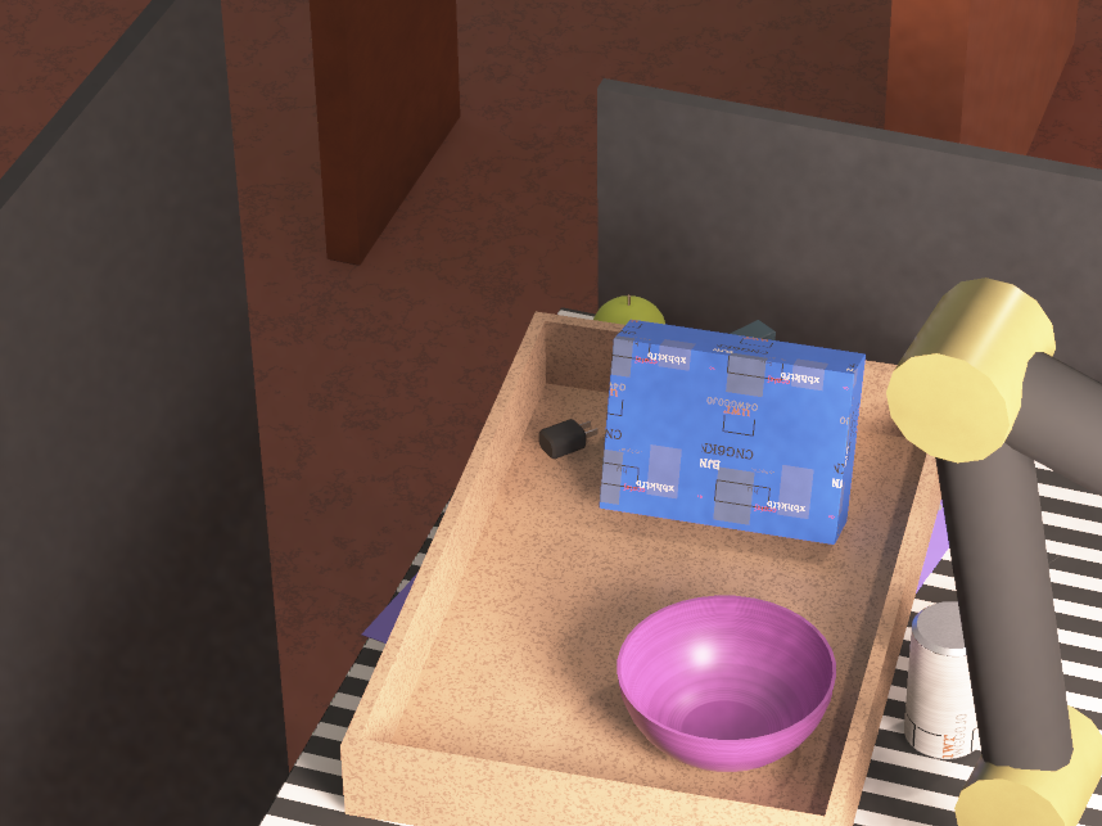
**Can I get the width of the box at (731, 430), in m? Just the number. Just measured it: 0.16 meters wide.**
0.16

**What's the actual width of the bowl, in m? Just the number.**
0.13

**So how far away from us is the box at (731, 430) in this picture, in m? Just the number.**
2.13

